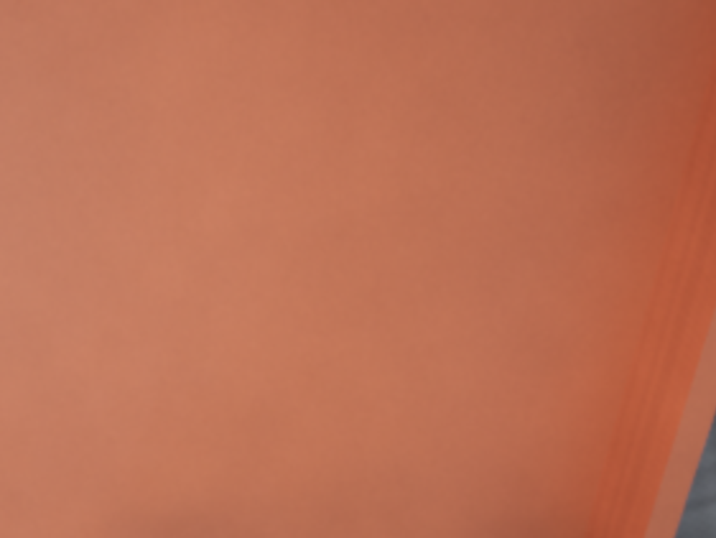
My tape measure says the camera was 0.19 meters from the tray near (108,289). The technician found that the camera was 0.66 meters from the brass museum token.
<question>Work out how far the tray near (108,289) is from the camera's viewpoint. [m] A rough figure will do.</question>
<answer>0.19 meters</answer>
